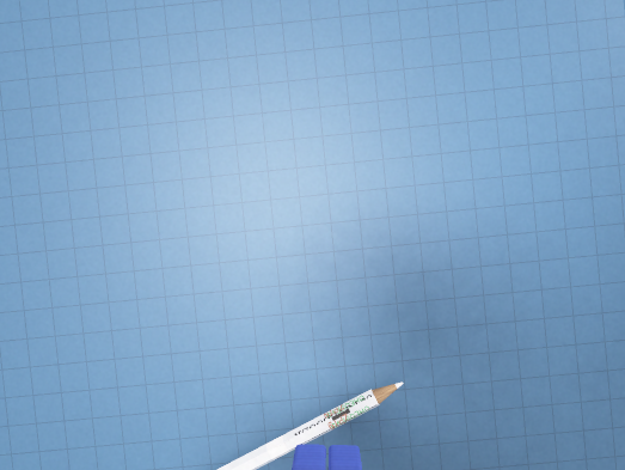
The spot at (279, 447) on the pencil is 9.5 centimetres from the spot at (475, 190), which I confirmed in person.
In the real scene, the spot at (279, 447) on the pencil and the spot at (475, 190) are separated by 9.5 centimetres, point to point.
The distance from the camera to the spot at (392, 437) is 15.4 centimetres.
